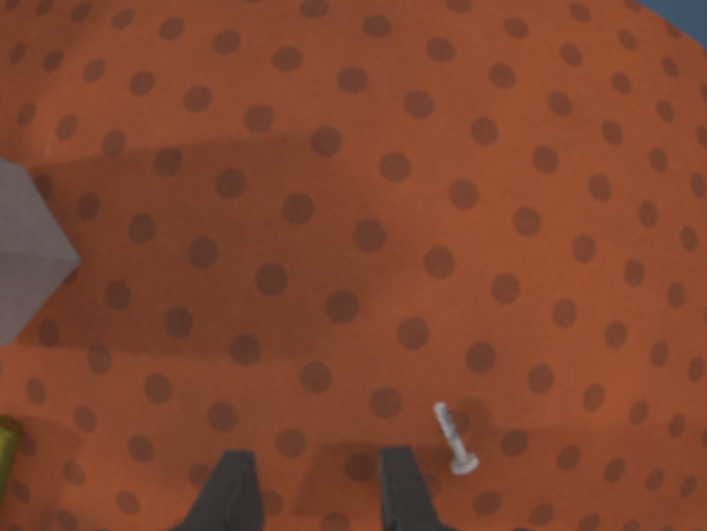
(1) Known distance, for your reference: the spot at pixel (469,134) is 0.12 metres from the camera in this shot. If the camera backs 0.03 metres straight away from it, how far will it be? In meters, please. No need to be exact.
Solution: Going by the figure you gave, it's 0.15 metres.
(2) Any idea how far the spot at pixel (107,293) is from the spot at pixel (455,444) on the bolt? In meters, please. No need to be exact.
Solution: I get 0.1 metres.
